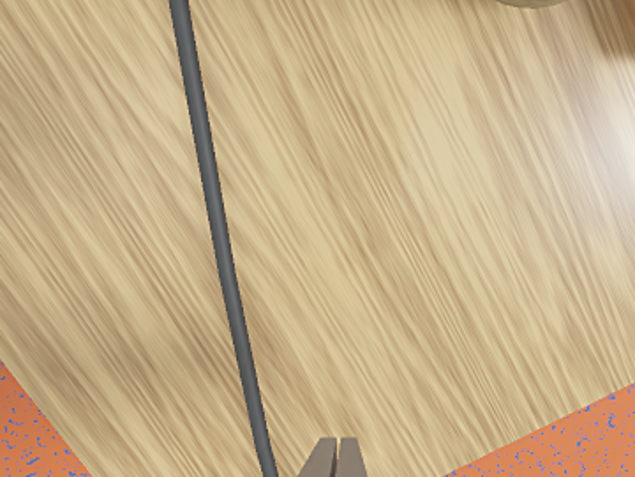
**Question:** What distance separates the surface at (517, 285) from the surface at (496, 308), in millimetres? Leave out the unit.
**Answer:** 12

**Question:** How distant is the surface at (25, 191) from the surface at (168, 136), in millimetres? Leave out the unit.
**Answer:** 55

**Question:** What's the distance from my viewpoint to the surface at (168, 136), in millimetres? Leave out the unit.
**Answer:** 184

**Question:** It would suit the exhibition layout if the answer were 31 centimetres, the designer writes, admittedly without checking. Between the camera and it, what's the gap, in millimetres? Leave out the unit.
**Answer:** 184

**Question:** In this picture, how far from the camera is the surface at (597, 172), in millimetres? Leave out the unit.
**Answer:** 172

